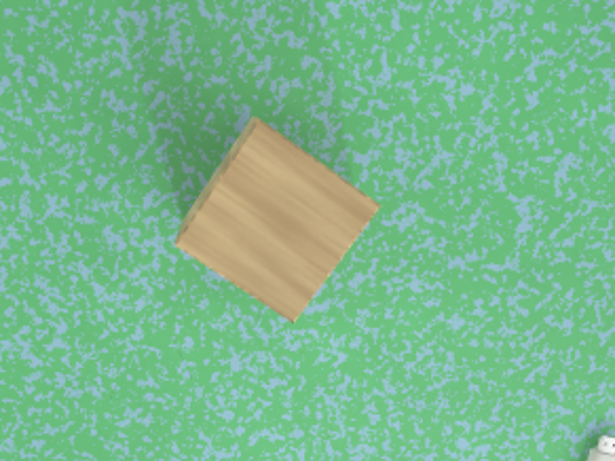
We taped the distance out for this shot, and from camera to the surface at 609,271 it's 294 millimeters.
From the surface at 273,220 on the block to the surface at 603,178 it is 144 millimeters.
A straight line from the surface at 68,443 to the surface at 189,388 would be 61 millimeters long.
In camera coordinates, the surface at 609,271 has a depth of 294 millimeters.
